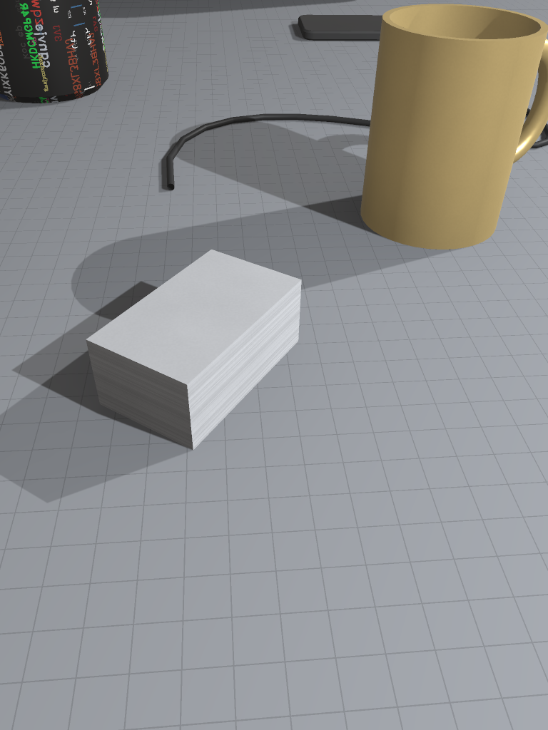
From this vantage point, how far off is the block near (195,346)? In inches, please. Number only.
7.7

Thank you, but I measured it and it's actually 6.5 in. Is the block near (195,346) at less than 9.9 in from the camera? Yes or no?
yes

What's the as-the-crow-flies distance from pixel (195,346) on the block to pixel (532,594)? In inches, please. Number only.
3.8

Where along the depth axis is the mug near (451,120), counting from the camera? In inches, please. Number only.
8.7

